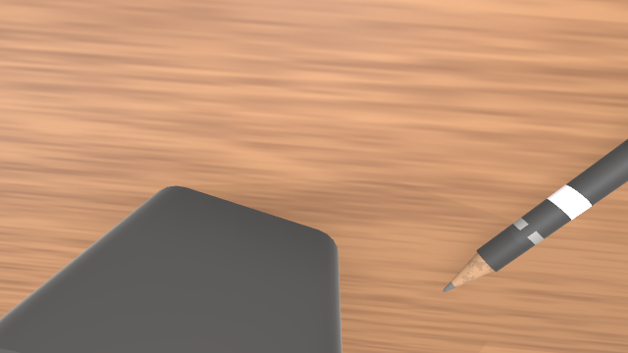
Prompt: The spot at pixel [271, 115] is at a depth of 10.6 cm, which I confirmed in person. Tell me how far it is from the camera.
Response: 10.6 cm

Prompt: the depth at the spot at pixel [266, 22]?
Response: 9.5 cm

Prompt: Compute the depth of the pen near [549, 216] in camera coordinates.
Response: 10.6 cm

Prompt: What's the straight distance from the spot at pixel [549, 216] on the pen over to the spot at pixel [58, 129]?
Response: 17.8 cm

